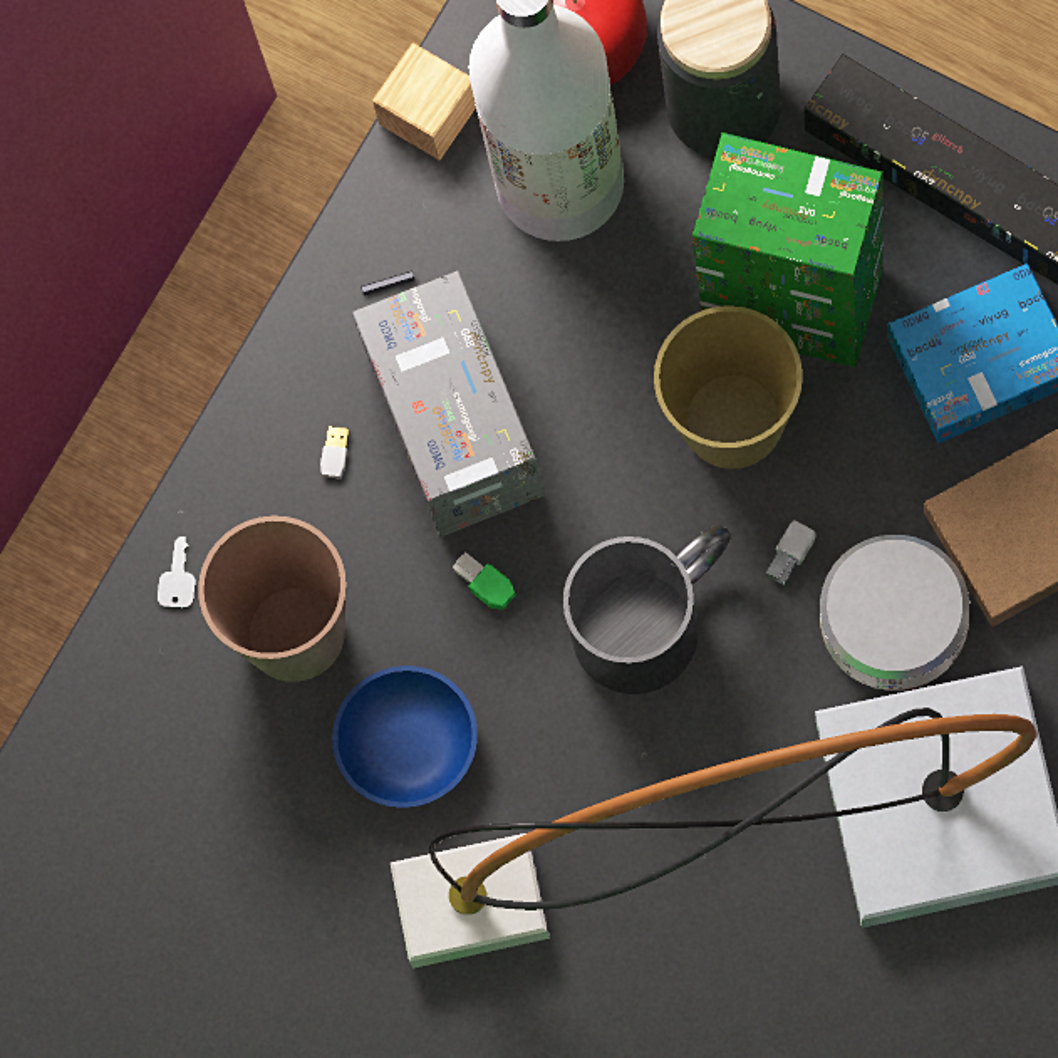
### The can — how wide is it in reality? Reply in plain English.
My estimate is 0.3 ft.

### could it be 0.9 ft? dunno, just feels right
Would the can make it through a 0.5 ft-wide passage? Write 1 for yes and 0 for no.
1

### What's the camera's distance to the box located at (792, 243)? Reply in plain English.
8.5 ft from the camera.

